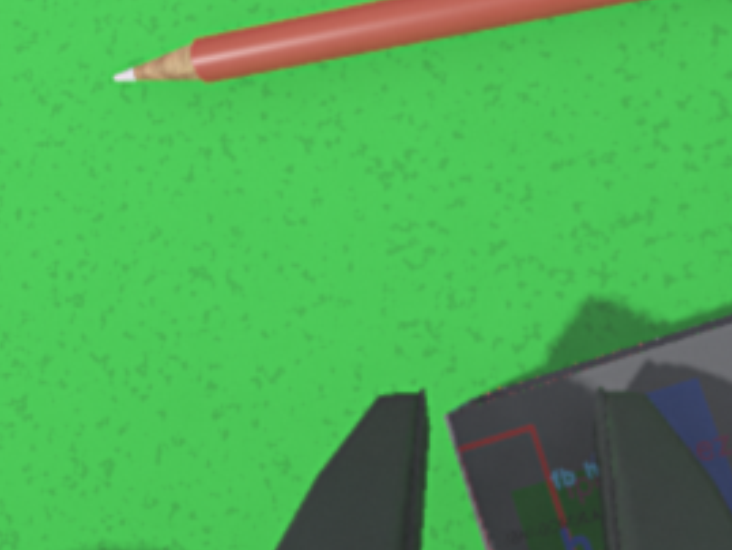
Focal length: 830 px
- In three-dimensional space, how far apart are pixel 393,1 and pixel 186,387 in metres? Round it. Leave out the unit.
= 0.08
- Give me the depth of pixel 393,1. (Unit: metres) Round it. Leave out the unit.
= 0.13
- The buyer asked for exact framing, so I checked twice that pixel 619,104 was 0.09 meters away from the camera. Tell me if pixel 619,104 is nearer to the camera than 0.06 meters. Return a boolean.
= false
